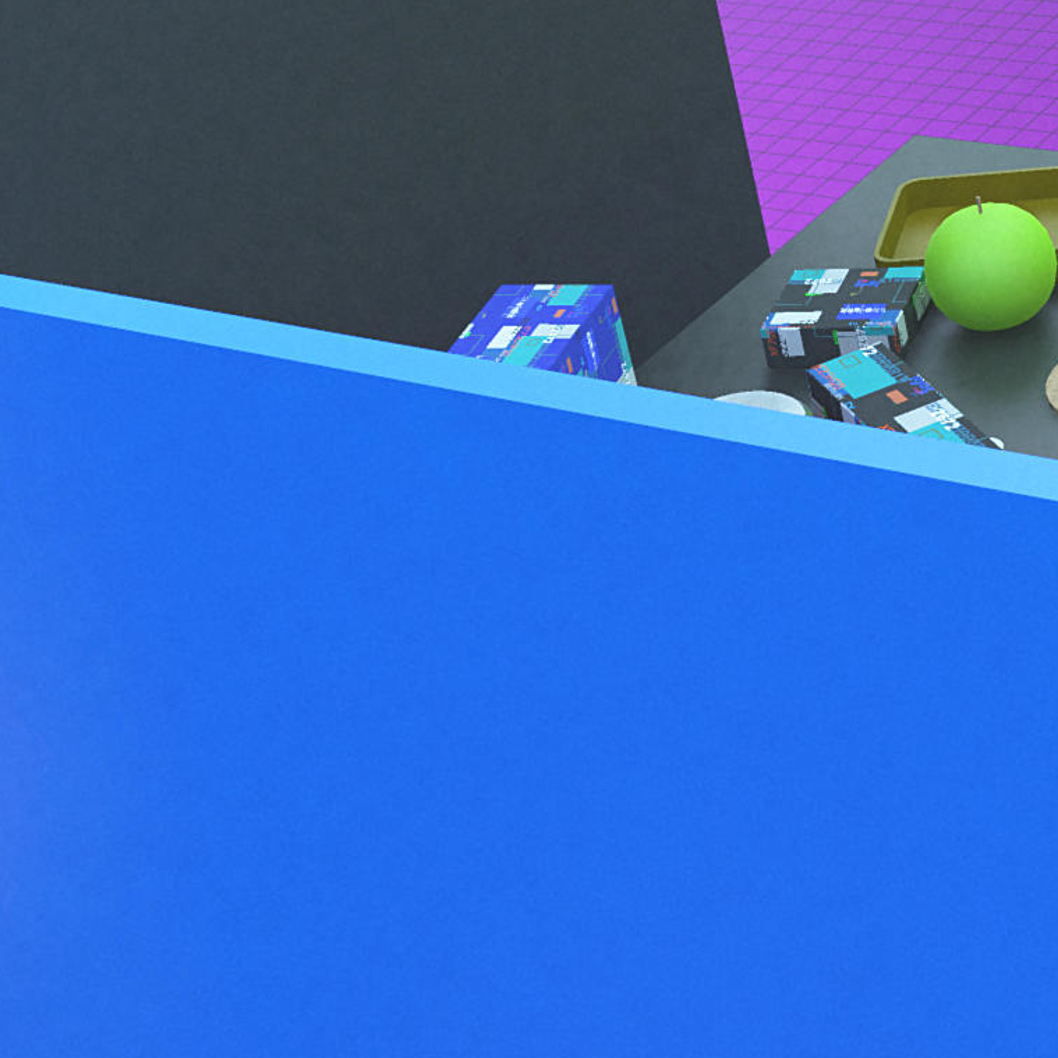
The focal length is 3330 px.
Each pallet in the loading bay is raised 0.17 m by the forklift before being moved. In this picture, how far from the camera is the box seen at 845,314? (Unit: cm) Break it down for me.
Actual span ≈ 9.8 cm
Edge pixels: (765, 321), (929, 310)
Span in pixels = sqrt((929 - 765)^2 + (321 - 310)^2) = 164 px
Distance from the camera = focal length * actual span / span in pixels = 3330 * 9.8 / 164 = 199.0 cm
